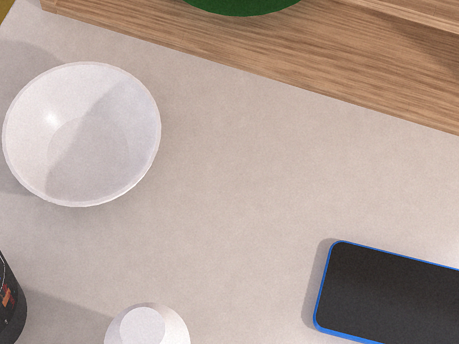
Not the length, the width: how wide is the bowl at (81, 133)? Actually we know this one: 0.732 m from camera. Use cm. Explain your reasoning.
Distance = 73.2 cm (given)
Endpoints: (13, 99), (149, 167)
Size in the image = sqrt((149 - 13)**2 + (167 - 99)**2) = 152 px
Focal length ~ 1170 px
True size = distance * size in the image / focal length = 73.2 * 152 / 1170 = 9.5 cm
